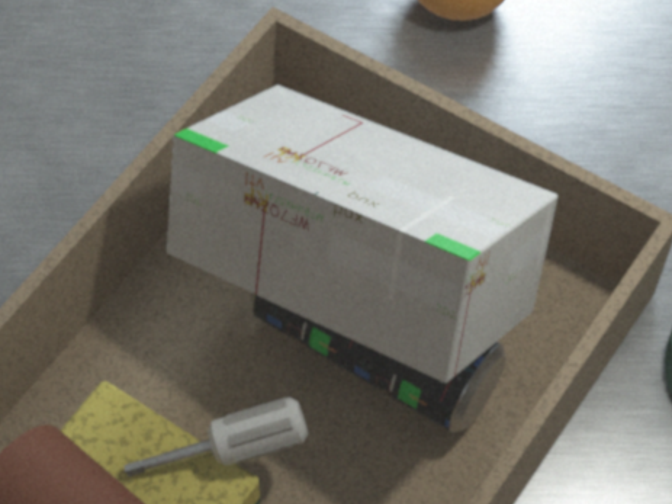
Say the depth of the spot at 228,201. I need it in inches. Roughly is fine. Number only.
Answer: 30
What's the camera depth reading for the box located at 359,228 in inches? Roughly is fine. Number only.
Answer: 28
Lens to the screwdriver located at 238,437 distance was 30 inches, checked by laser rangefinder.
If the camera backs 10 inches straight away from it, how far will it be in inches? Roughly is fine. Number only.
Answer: 40
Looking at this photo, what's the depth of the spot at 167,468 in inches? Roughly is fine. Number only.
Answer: 31
